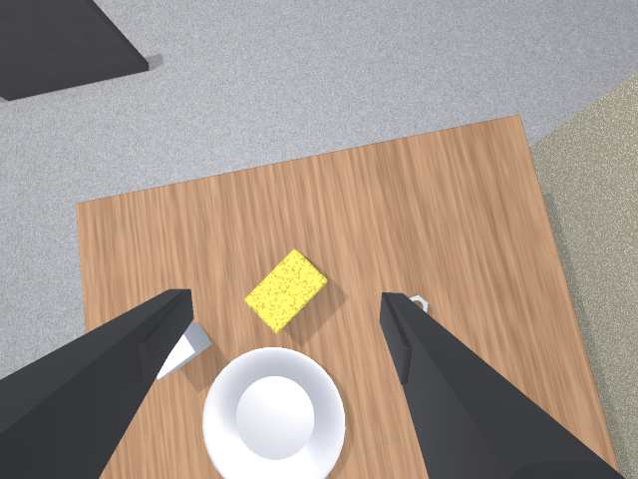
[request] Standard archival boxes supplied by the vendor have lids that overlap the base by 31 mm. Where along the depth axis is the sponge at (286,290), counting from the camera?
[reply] Approximately 374 mm.
